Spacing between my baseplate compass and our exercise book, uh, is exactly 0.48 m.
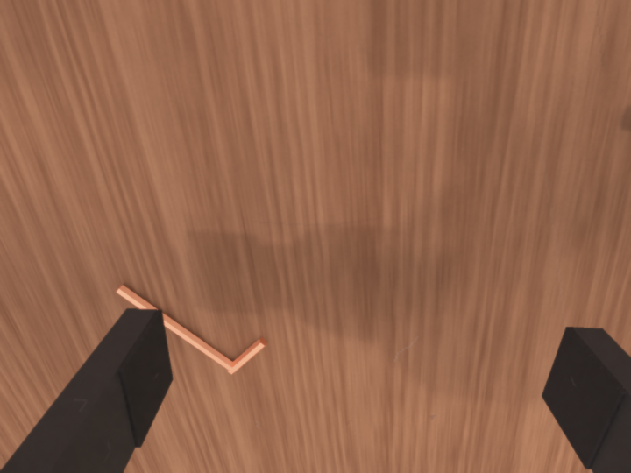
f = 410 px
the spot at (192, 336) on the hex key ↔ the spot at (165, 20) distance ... 0.105 m.
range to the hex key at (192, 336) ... 0.152 m.
